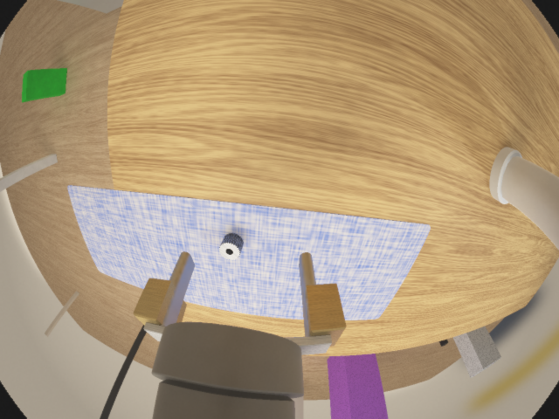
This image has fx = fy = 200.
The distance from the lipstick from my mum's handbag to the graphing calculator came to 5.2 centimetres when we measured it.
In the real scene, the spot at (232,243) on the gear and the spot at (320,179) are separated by 12.2 centimetres, point to point.
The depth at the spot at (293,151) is 20 centimetres.
